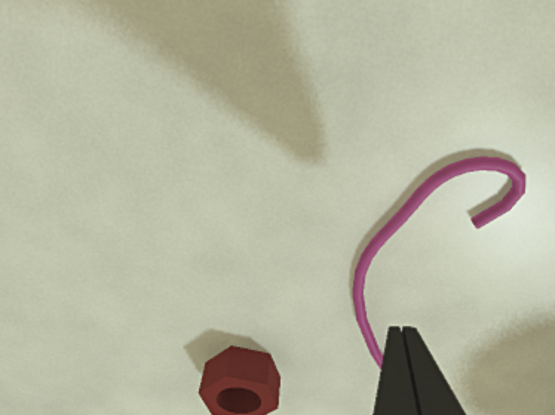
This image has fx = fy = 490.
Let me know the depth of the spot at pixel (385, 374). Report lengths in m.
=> ~0.095 metres
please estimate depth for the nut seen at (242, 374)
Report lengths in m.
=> ~0.17 metres
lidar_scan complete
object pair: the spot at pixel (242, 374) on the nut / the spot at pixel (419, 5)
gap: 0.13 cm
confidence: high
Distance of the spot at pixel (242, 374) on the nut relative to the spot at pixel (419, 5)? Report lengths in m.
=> It looks closer to 0.128 metres, so I'd double-check that 0.13 cm.
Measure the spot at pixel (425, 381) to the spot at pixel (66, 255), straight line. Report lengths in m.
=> ~0.117 metres
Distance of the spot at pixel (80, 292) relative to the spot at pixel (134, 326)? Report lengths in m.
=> ~0.022 metres
